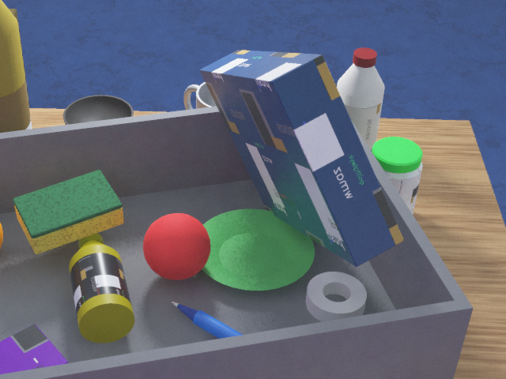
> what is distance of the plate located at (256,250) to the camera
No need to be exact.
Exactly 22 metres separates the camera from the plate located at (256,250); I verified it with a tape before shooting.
That 22 metres doesn't fit this picture. I'd estimate 1.1 metres.
